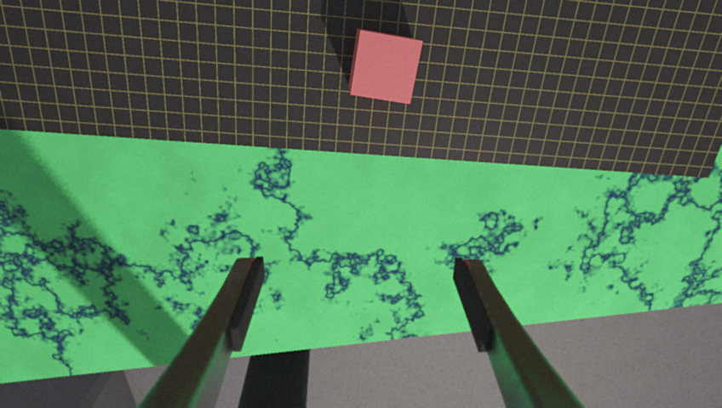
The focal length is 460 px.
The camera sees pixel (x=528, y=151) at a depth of 17 inches.
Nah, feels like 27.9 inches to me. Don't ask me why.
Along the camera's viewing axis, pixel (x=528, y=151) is 17 inches out.
